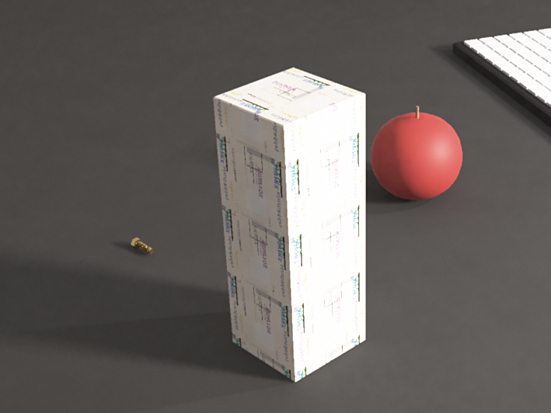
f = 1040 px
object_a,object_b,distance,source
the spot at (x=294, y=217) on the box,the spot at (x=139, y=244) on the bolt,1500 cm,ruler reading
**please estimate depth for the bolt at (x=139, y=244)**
84.7 cm

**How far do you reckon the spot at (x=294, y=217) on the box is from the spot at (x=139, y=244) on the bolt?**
Roughly 24.8 cm. The 1500 cm figure must have the wrong number or unit.

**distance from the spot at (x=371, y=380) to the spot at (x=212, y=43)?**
68 cm

